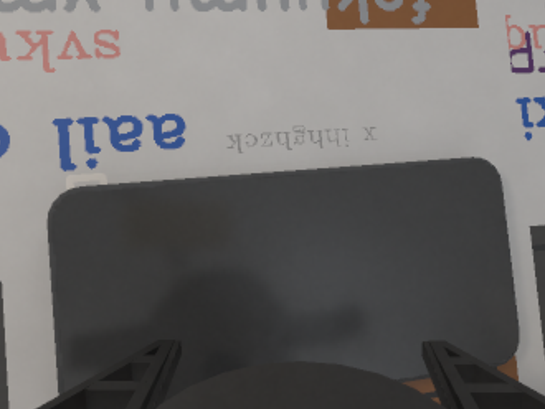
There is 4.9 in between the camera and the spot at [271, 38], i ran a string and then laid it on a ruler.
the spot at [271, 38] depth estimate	4.9 in
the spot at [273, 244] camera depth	4.6 in
